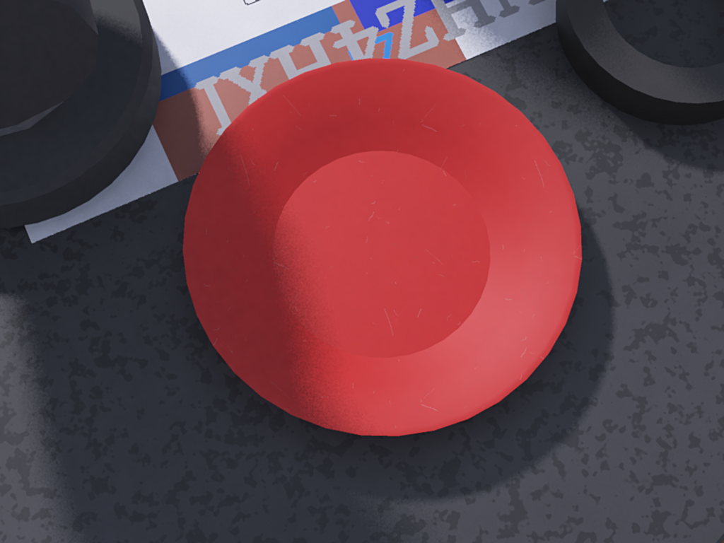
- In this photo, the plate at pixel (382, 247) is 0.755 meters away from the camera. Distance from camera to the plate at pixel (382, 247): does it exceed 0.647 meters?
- Yes.
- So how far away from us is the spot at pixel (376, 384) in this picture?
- 0.721 meters.
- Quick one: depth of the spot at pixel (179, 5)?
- 0.807 meters.
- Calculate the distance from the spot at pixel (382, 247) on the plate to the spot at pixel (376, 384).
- 0.087 meters.
